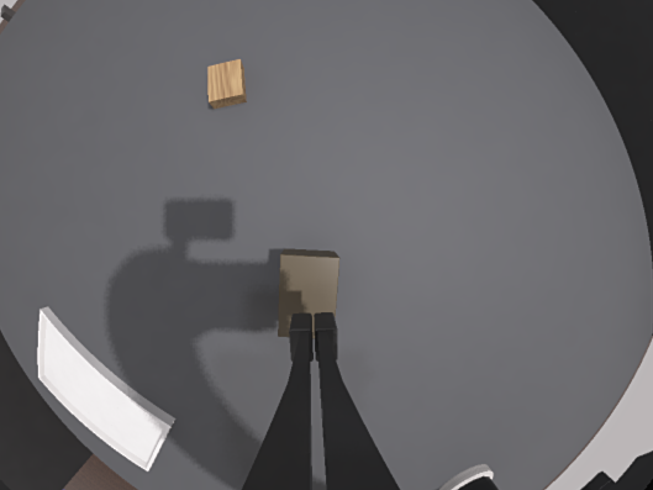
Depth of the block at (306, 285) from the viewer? 0.166 m
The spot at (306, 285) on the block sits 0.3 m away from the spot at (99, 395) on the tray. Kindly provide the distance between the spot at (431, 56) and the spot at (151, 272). 0.321 m
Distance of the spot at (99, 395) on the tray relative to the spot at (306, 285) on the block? 0.3 m
